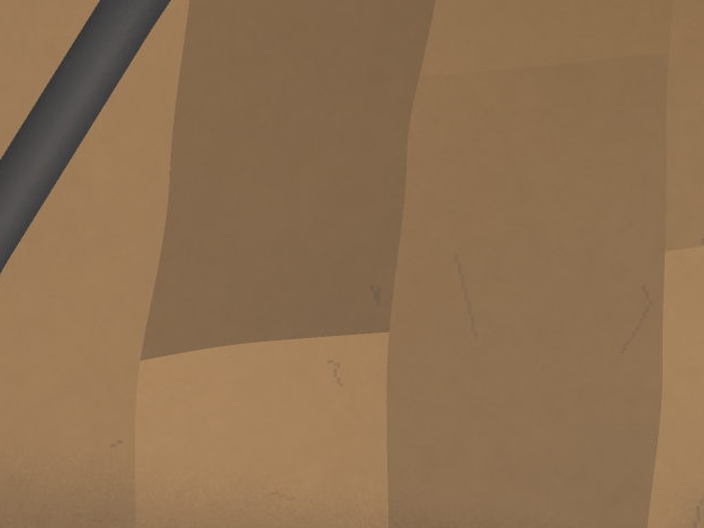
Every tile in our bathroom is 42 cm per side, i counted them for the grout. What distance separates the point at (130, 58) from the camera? approx. 38.9 cm
